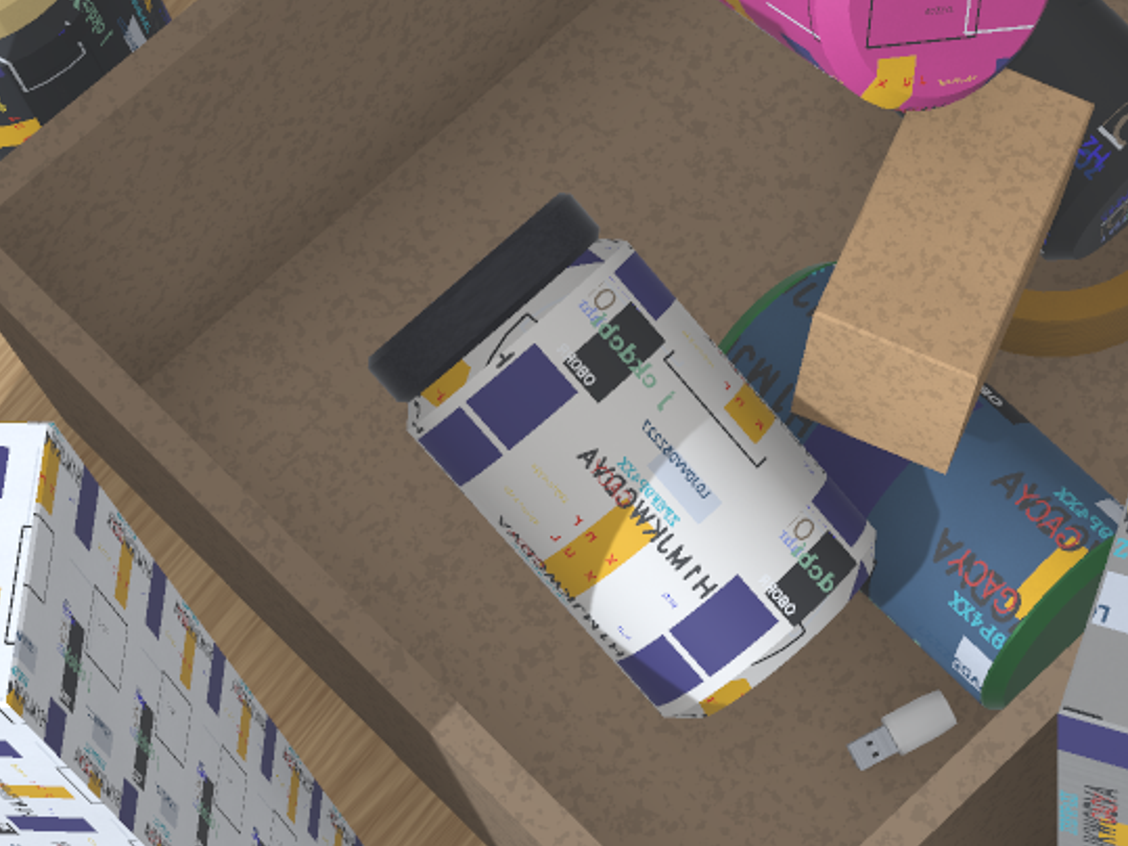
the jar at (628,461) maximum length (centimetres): 12
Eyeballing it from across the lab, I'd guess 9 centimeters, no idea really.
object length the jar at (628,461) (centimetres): 12
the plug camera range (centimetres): 87
